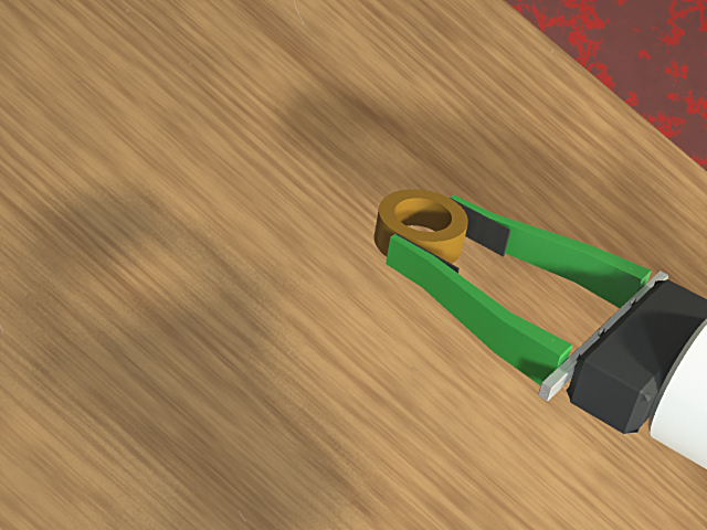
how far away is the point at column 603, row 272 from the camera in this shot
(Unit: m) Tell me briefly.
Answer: About 0.628 m from the camera.
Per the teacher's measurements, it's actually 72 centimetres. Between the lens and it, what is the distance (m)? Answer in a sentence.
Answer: The stated value is 0.72 m.
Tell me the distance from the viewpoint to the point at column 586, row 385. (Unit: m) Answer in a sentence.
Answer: The camera is 0.64 m from the point at column 586, row 385.
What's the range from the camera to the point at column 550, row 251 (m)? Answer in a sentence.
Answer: It's 0.734 m away.
